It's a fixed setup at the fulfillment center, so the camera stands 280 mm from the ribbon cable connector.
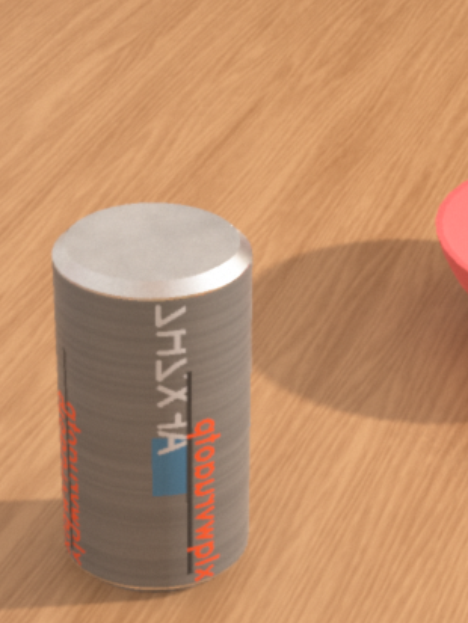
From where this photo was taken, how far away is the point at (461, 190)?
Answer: 901 mm
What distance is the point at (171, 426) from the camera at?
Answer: 676 mm
